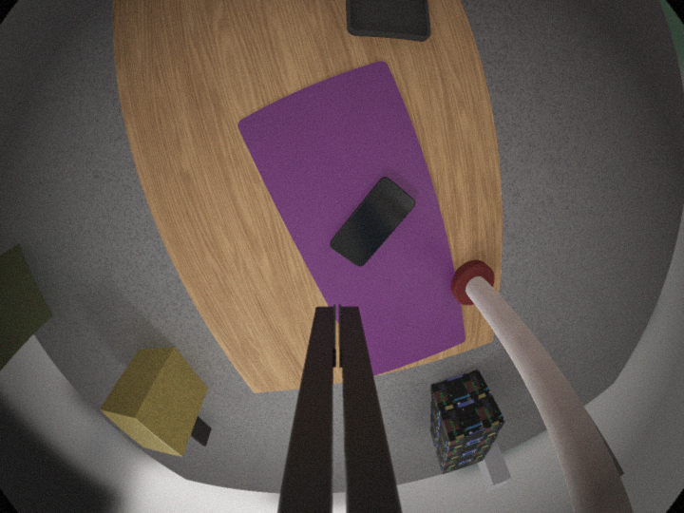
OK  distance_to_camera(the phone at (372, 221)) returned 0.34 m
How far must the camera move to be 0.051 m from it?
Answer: 0.289 m
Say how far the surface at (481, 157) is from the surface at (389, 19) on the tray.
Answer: 0.232 m
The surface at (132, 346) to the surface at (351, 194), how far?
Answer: 1.857 m
